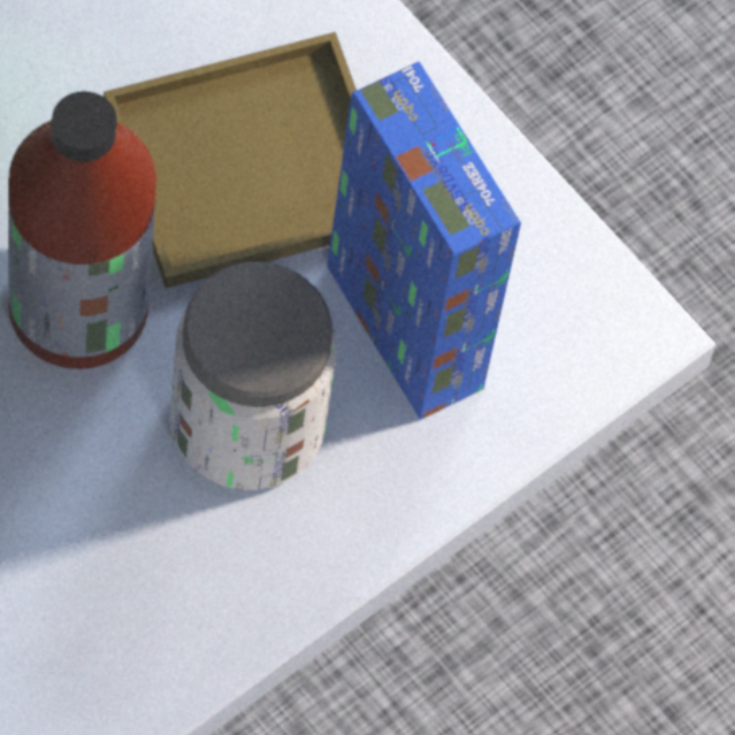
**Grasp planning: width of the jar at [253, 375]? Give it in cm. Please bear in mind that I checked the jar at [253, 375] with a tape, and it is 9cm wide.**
9

